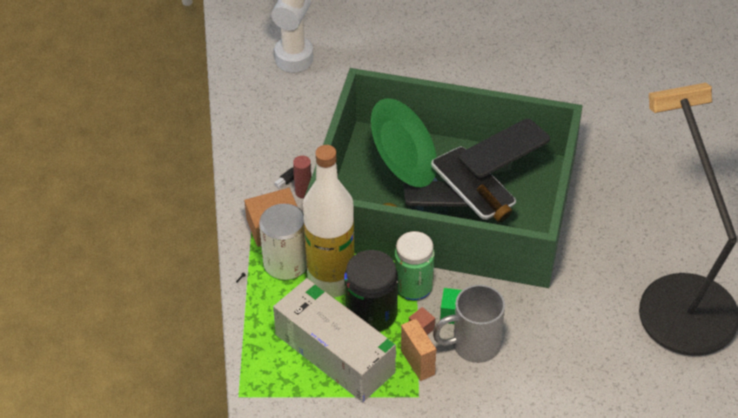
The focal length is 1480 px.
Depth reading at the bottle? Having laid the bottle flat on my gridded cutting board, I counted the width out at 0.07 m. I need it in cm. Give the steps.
Actual size ≈ 7.0 cm (your figure)
Endpoints: (303, 222), (353, 220)
Size in pixels = √((353 − 303)² + (222 − 220)²) = 50 px
Distance from the camera = focal length × actual size / size in pixels = 1480 × 7.0 / 50 = 207.2 cm
